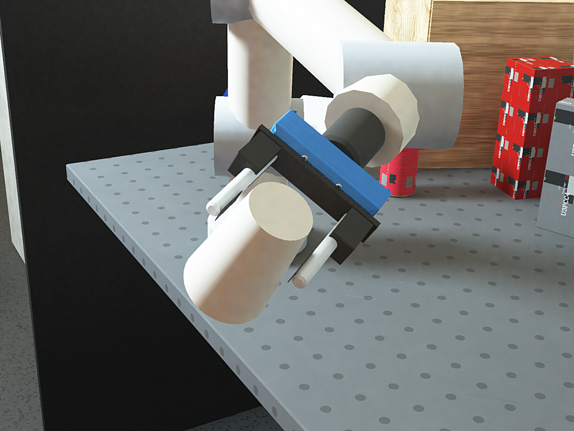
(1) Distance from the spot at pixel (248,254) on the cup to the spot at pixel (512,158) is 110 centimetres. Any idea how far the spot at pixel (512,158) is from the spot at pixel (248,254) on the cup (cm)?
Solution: It comes to 110 centimetres.
